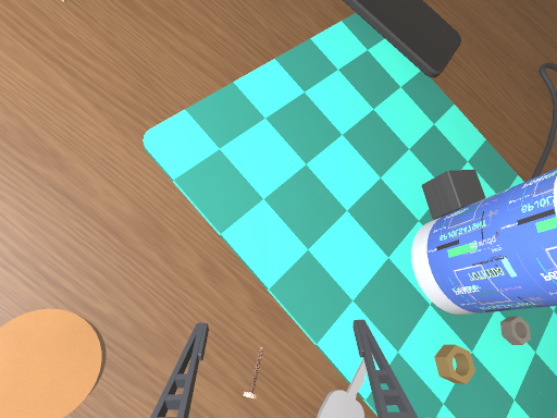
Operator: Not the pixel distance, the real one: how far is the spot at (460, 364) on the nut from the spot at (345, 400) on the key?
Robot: About 8 centimetres.
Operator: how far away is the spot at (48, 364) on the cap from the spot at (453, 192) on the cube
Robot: About 24 centimetres.
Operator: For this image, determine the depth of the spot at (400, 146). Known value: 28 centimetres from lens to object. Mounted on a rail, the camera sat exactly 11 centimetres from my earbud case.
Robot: 28 centimetres.
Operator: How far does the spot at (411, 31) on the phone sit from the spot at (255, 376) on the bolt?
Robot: About 30 centimetres.
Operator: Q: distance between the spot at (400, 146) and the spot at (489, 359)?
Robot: About 16 centimetres.
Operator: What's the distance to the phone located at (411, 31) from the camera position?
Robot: About 32 centimetres.
